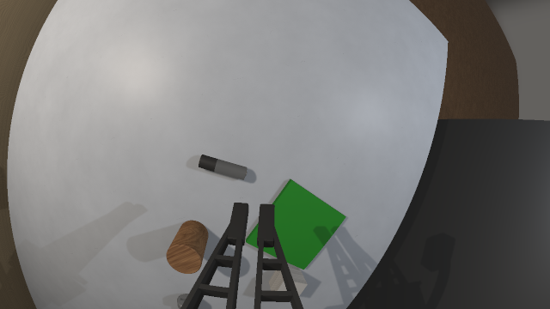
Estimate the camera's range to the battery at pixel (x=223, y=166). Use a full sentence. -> The camera sees the battery at pixel (x=223, y=166) at a depth of 0.2 meters.
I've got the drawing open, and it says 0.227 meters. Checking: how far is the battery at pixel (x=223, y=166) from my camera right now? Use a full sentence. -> The battery at pixel (x=223, y=166) has a depth from the camera of 0.227 meters.
